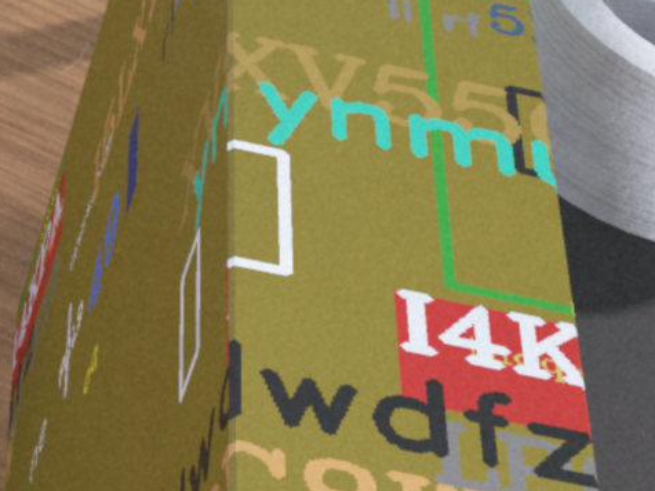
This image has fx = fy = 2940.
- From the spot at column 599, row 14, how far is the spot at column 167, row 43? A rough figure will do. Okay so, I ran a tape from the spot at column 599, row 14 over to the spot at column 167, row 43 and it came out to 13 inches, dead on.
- 13 inches
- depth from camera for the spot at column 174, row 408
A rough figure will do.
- 23 inches
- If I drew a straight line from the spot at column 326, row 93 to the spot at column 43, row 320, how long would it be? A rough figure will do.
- 10 inches
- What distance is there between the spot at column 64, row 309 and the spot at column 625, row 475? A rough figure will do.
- 8 inches
